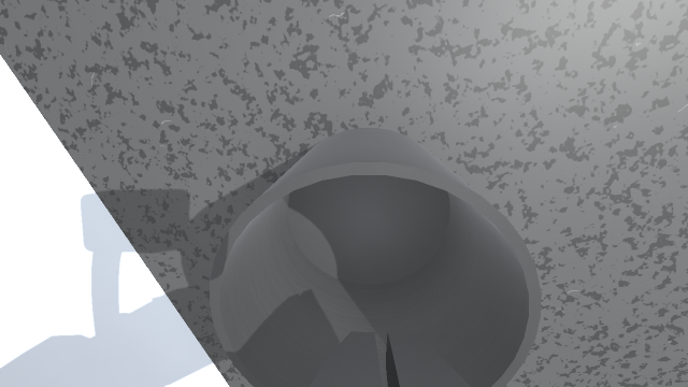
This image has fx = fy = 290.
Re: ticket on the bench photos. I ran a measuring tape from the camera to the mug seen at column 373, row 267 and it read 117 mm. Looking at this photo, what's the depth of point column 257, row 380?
66 mm
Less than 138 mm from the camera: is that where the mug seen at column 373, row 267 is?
Yes
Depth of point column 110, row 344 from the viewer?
148 mm
